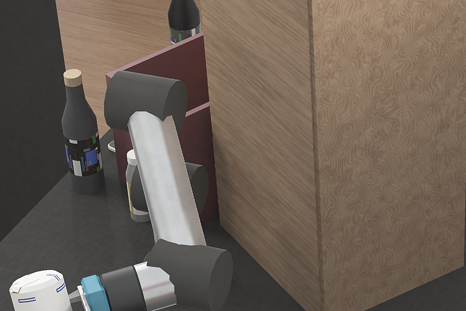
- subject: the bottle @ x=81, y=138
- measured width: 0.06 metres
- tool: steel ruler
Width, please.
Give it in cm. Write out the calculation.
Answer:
True span = 6.0 cm (given)
There's nothing to calculate: the width is 6.0 cm.
